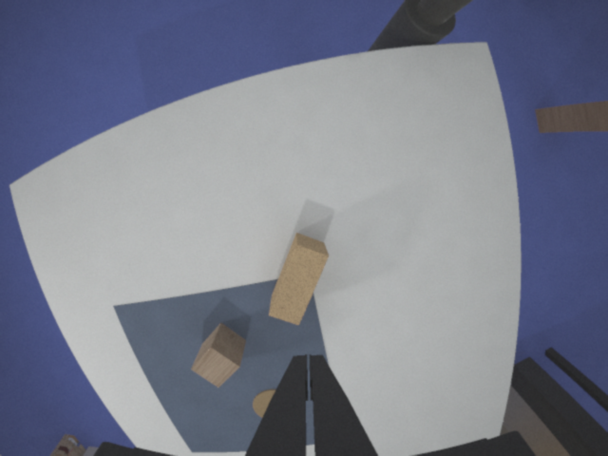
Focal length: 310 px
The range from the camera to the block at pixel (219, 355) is 419 mm.
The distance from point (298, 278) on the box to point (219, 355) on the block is 170 mm.
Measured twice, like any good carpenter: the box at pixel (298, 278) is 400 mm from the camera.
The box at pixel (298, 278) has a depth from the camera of 400 mm.
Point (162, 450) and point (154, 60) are 1403 mm apart.
